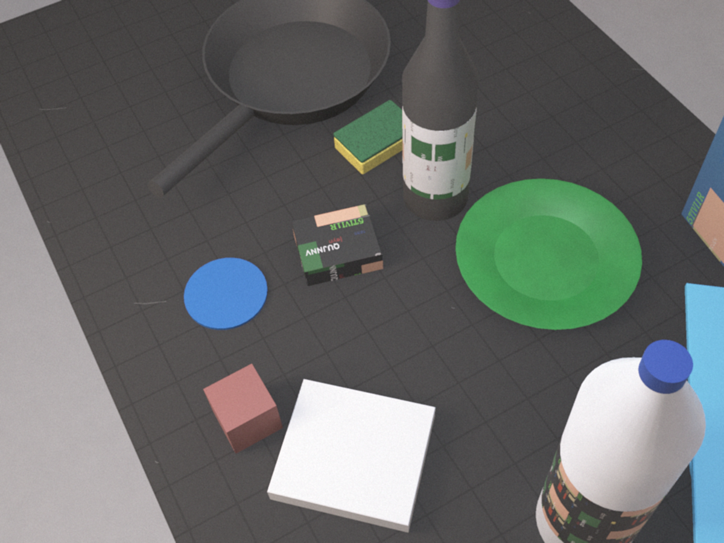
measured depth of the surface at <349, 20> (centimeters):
117
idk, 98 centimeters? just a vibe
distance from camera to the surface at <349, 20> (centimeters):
117
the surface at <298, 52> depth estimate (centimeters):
116
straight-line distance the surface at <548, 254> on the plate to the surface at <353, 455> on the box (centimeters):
32
